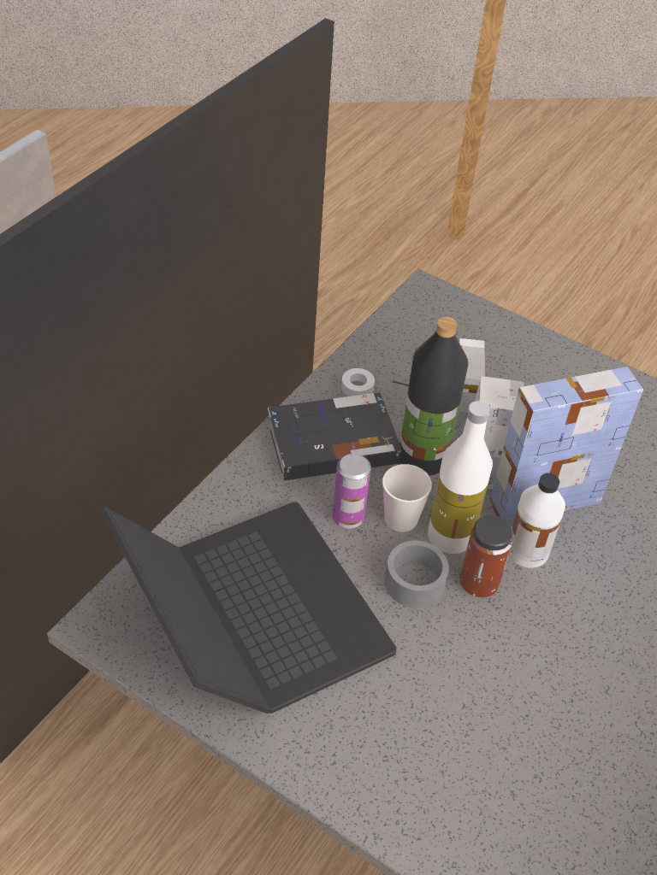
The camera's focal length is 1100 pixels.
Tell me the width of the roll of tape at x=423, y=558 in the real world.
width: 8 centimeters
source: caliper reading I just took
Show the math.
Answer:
Actual size = 8.0 cm (given)
No estimate is needed, so the answer is 8.0 cm.
